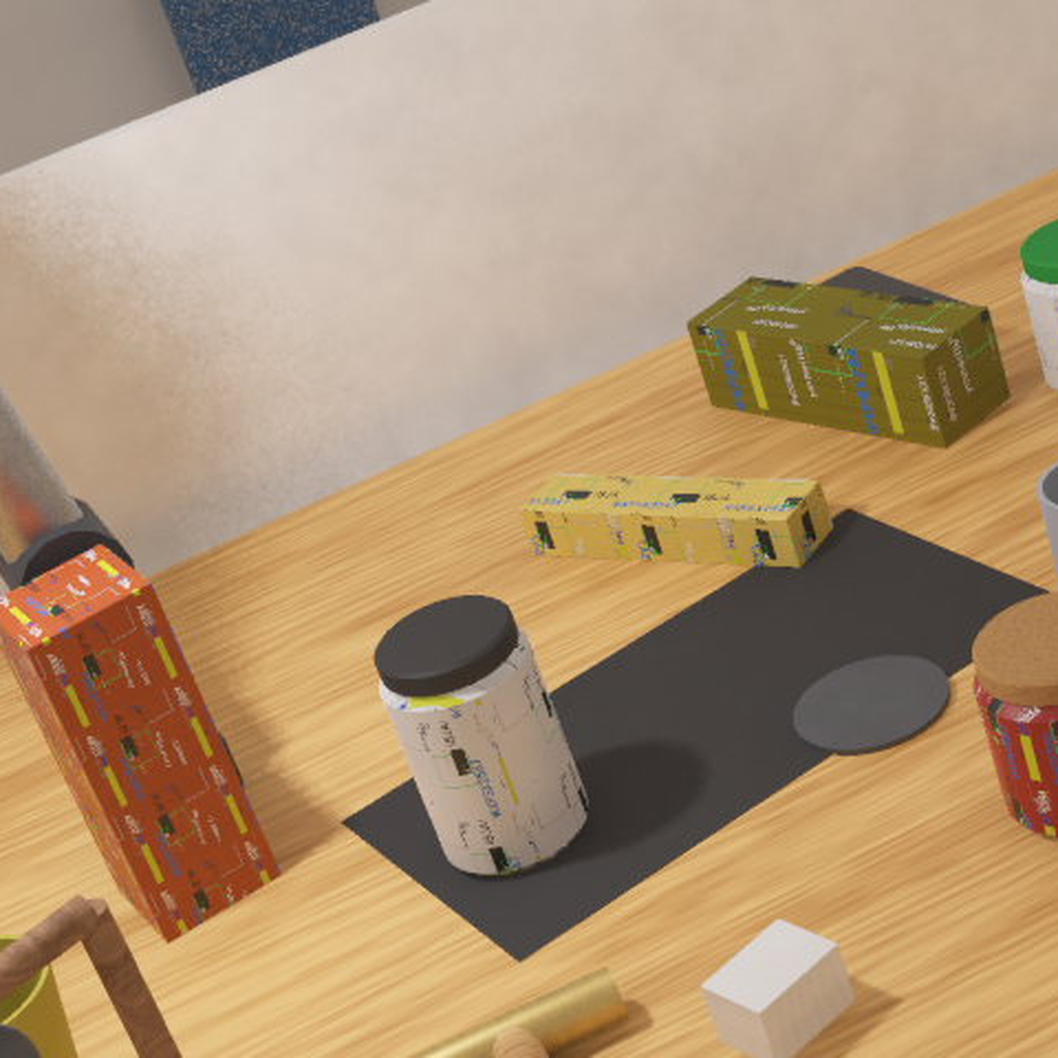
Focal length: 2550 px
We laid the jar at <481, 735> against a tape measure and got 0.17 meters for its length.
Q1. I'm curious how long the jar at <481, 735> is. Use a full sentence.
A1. The true length of the jar at <481, 735>, not its pixel size, is 0.17 meters.

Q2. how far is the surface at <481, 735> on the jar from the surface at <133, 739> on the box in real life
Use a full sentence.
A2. From the surface at <133, 739> on the box to the surface at <481, 735> on the jar it is 0.22 meters.

